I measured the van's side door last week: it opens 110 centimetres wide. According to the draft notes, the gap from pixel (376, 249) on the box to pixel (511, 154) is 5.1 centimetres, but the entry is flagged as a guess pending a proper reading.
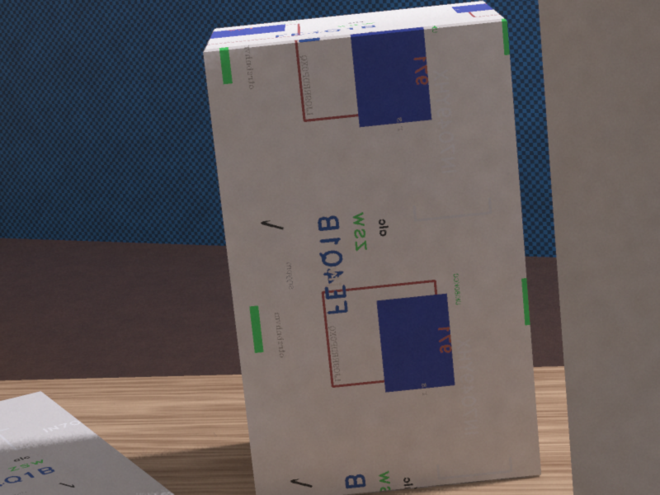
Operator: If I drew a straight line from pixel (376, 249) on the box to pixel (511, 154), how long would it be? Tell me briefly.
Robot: Just about 5.5 centimetres.
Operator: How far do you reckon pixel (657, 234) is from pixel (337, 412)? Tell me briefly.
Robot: About 22.8 centimetres.
